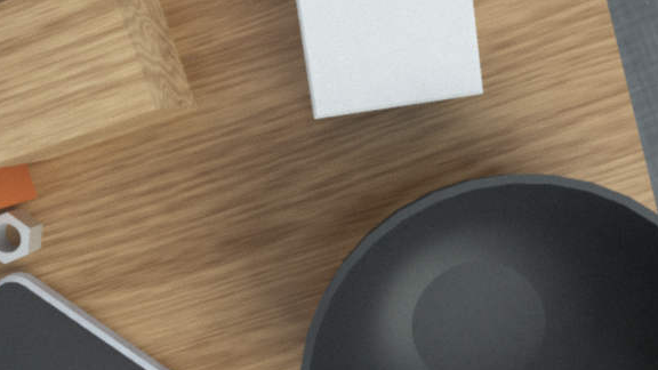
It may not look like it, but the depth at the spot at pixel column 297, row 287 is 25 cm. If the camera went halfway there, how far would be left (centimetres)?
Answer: 12.5 cm
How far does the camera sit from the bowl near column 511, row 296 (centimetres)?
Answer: 24.4 cm
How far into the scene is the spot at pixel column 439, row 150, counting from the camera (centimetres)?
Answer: 24 cm
